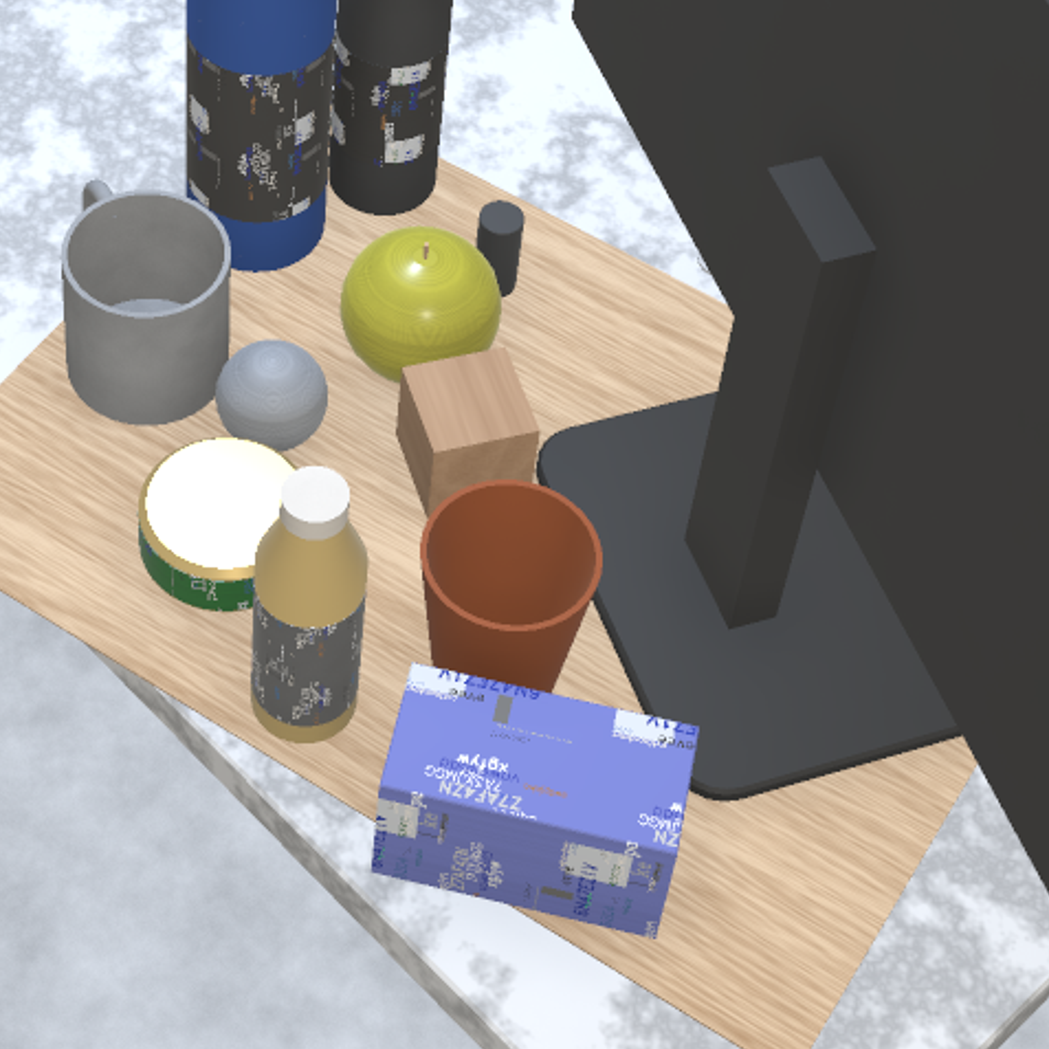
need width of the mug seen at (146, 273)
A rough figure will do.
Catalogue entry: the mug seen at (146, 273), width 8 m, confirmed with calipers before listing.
I think there's been a mix-up: it looks like 8 cm, not 8 m.

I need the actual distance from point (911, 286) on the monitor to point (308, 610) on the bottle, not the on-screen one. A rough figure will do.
Looks like 30 cm.

